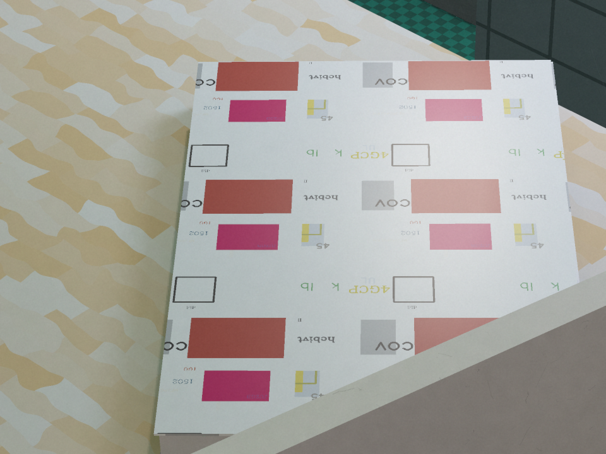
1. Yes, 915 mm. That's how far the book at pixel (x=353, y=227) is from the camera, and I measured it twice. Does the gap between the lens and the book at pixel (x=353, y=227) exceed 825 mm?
yes
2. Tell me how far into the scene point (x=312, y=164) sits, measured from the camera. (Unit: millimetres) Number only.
952
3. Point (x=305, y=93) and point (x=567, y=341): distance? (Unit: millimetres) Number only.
331
